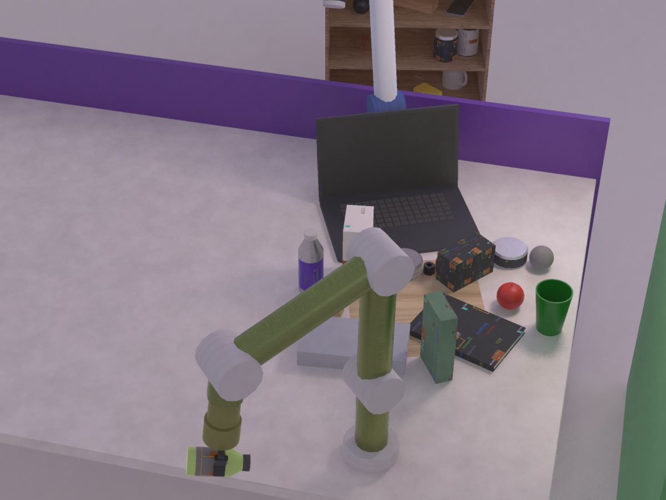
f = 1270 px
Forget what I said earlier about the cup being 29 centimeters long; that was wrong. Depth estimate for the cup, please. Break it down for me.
Real span ≈ 12.3 cm
Opposite edges: (554, 279), (554, 335)
Span in pixels = 335 - 279 = 56 px
Depth = focal length * real span / span in pixels = 1270 * 12.3 / 56 = 278.9 cm
